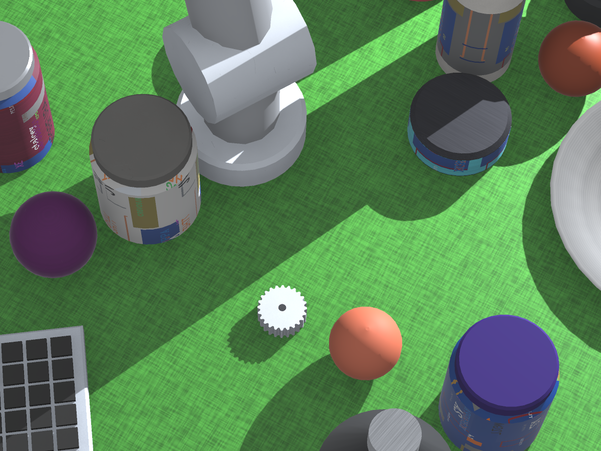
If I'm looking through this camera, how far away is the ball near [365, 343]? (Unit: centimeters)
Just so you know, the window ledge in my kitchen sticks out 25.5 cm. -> 119.6 cm
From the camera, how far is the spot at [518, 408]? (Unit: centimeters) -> 112 cm
